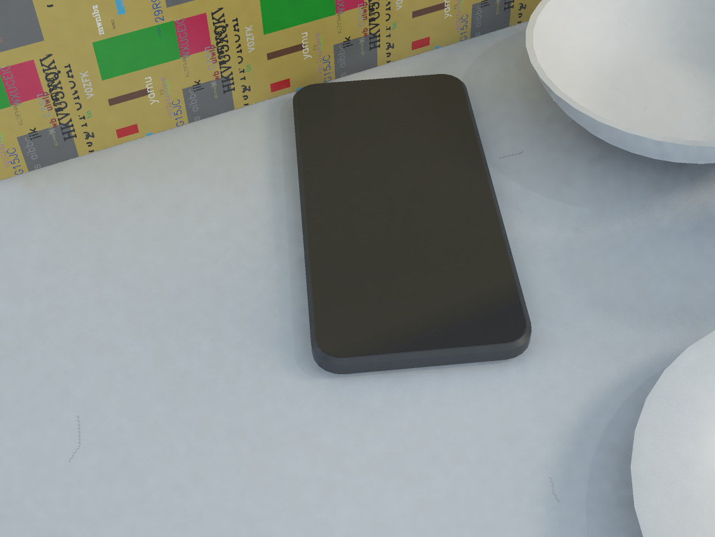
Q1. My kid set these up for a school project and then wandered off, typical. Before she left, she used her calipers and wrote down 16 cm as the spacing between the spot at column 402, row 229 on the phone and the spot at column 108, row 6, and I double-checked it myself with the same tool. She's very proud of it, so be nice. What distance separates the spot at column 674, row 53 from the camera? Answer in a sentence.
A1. The depth is 51.9 cm.

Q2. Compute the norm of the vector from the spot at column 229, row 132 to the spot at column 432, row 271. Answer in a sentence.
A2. I get 14.1 cm.

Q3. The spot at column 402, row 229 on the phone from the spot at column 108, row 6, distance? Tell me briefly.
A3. Straight line: 16 cm.

